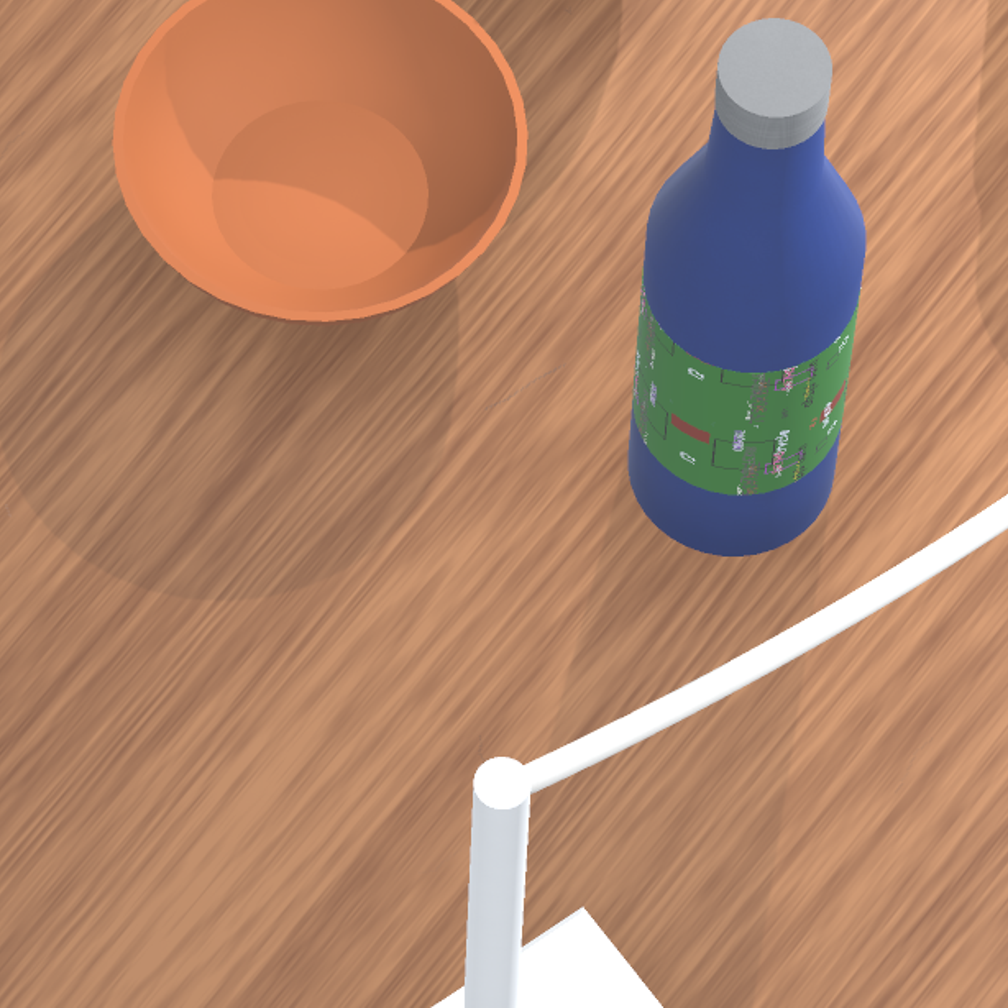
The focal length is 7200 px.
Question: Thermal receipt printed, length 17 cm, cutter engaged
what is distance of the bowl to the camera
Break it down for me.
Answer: Actual span: about 11.5 cm
Opposite edges: (184, 4), (456, 276)
Span in the image = sqrt((456 - 184)^2 + (276 - 4)^2) = 385 px
Distance from the camera = focal length * actual span / span in the image = 7200 * 11.5 / 385 = 215.1 cm
